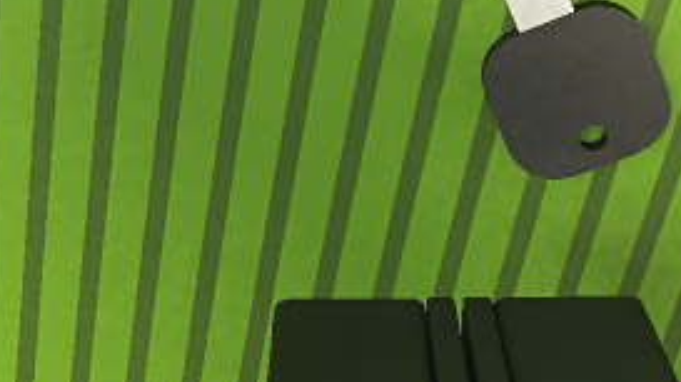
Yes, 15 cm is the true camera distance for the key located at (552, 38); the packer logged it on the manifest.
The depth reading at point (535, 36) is 15 cm.
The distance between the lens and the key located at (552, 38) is 15 cm.
